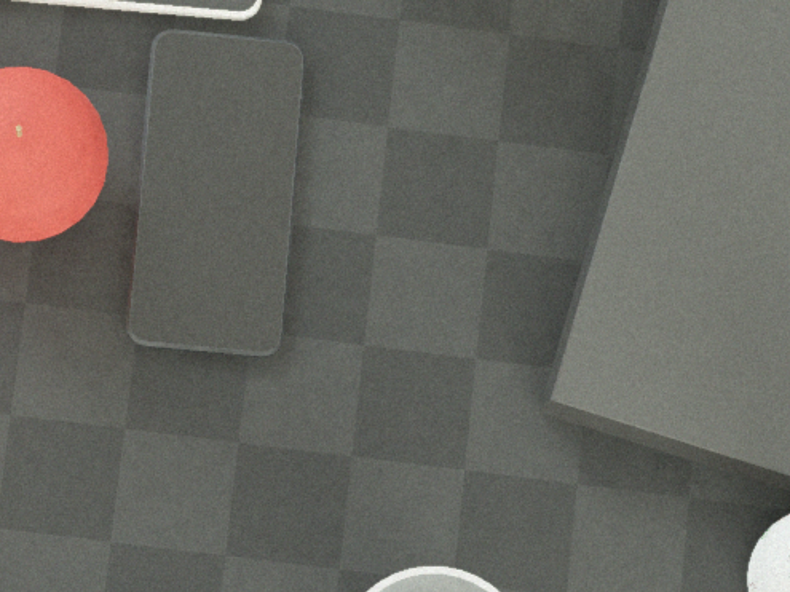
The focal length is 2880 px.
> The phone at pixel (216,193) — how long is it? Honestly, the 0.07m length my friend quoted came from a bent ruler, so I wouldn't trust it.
about 0.15m
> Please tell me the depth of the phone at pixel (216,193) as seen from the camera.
about 1.31m
